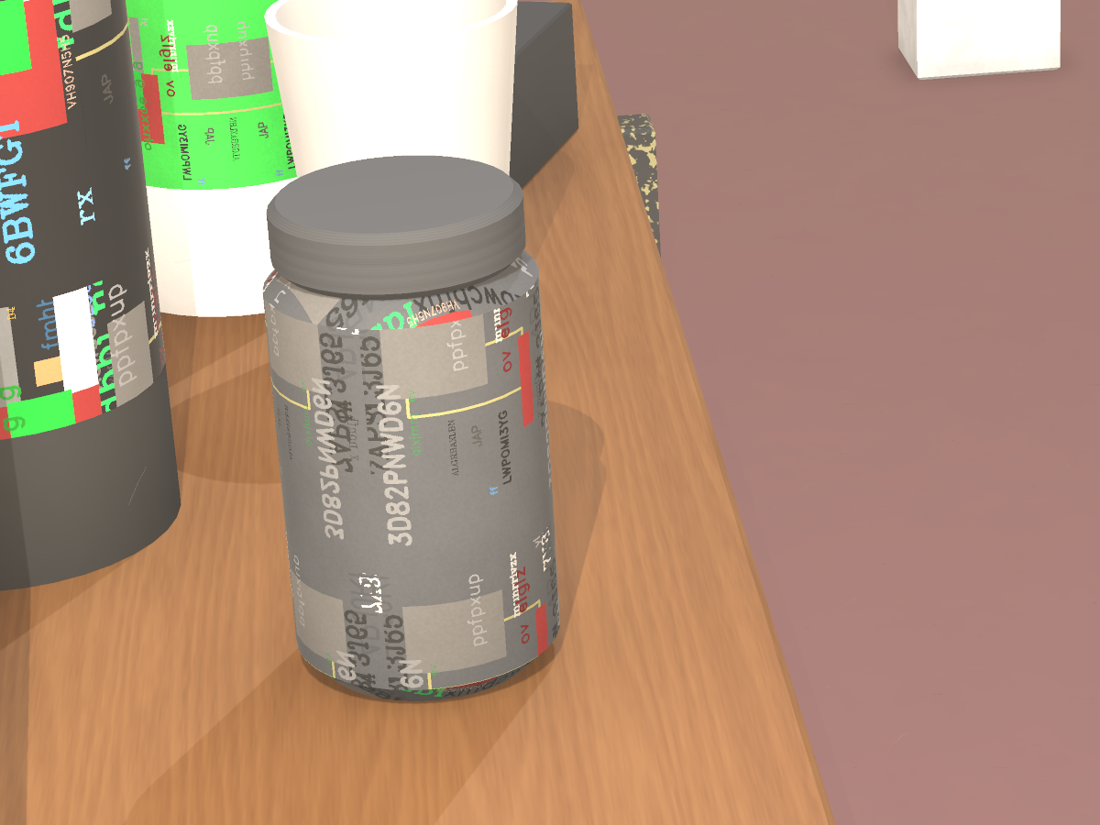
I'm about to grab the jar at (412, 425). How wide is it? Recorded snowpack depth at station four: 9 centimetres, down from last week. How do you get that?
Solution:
Depth ~ 70.5 cm
Edge pixels: (276, 437), (547, 419)
Apparent size = sqrt((547 - 276)**2 + (437 - 419)**2) = 272 px
Focal length ~ 3180 px
True size = depth * apparent size / focal length = 70.5 * 272 / 3180 = 6.0 cm
